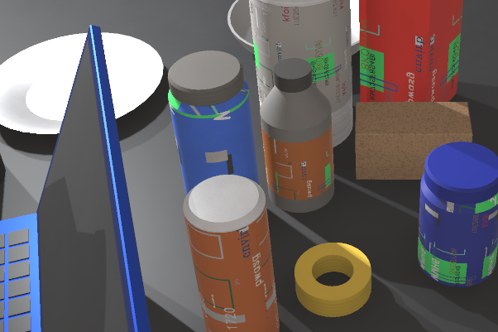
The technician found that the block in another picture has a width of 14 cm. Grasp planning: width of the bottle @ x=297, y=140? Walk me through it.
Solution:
Distance ≈ 68.3 cm
Endpoints: (262, 138), (332, 132)
Apparent size = √((332 − 262)² + (138 − 132)²) = 70 px
Focal length ≈ 840 px
True size = distance × apparent size ÷ focal length = 68.3 × 70 ÷ 840 = 5.7 cm
